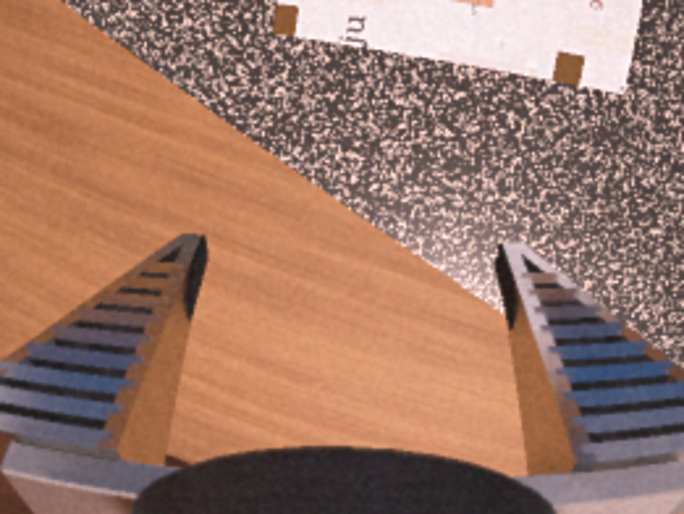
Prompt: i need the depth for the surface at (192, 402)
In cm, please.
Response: 31.6 centimetres

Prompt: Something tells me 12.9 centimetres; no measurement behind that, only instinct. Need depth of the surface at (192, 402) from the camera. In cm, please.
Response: 31.6 centimetres

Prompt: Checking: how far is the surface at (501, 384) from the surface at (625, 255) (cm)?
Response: 8.3 centimetres

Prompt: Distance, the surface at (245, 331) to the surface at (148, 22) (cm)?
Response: 14.5 centimetres

